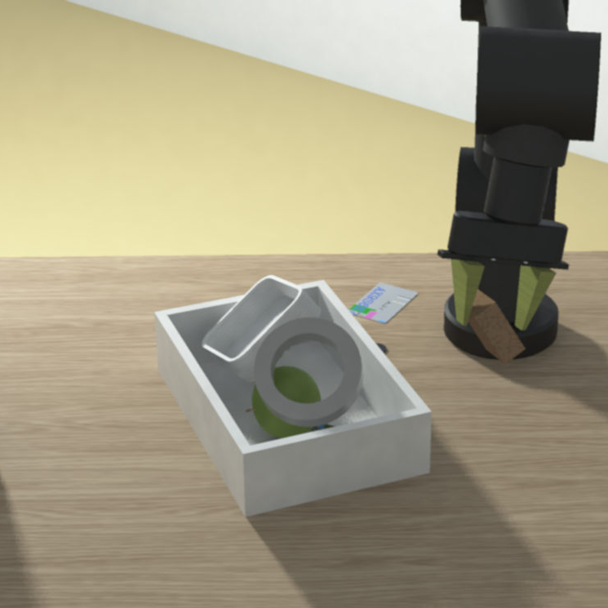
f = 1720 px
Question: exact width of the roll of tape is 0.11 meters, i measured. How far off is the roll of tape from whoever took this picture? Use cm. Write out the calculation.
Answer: Actual size = 11.0 cm (your figure)
Endpoints: (260, 396), (357, 347)
Size in the image = √((357 − 260)² + (396 − 347)²) = 109 px
Distance from the camera = focal length × actual size / size in the image = 1720 × 11.0 / 109 = 173.6 cm
